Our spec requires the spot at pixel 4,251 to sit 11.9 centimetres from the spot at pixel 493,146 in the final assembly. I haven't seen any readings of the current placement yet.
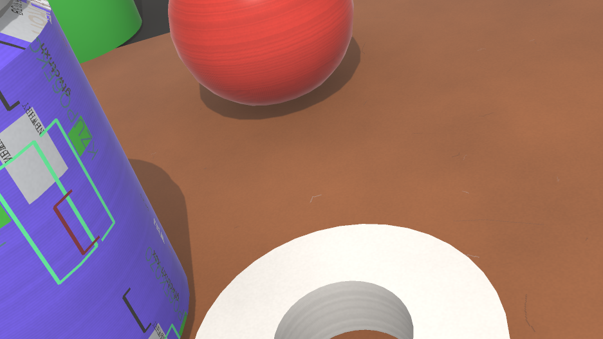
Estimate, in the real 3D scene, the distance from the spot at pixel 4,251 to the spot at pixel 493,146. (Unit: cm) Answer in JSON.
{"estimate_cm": 15.3}
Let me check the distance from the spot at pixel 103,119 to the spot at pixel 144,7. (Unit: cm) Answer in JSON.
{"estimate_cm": 29.2}
